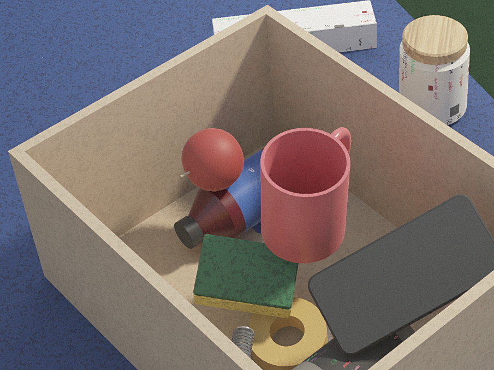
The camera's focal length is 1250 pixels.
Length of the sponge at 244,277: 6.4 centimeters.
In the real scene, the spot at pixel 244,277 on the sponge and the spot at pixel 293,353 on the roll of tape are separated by 5.9 centimeters, point to point.
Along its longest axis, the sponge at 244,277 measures 6.4 centimeters.
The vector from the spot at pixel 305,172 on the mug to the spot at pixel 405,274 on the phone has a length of 10.8 centimeters.
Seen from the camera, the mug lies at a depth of 83.4 centimeters.
